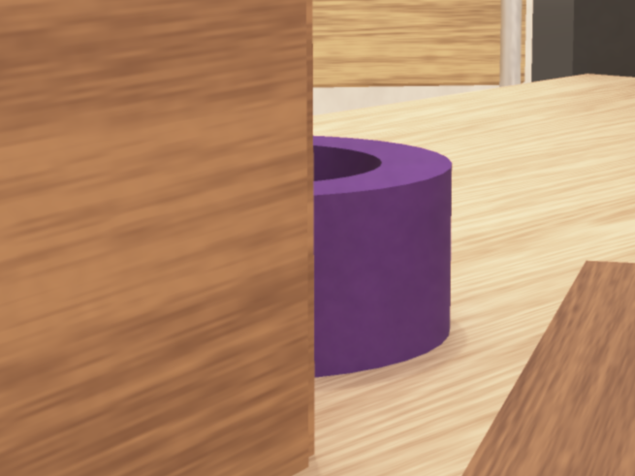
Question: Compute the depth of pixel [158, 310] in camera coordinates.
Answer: Around 34.7 cm.

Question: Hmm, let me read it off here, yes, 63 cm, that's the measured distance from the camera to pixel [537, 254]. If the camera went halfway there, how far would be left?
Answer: 31.5 cm.

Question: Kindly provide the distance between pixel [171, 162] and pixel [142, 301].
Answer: Around 2.7 cm.

